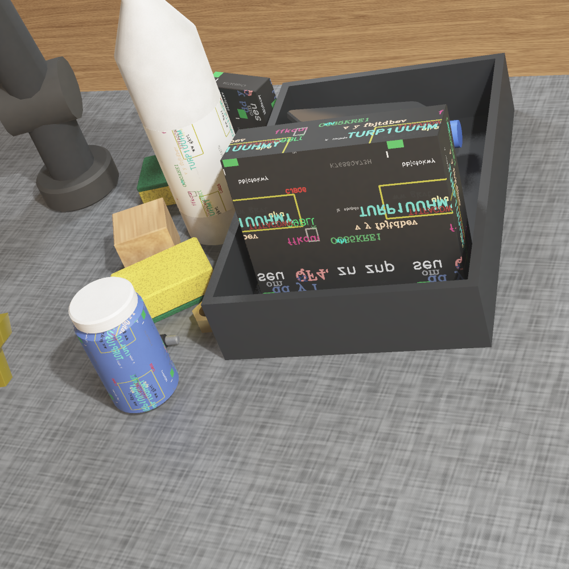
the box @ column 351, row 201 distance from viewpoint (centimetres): 103.3
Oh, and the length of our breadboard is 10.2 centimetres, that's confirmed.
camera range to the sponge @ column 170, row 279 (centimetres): 115.1
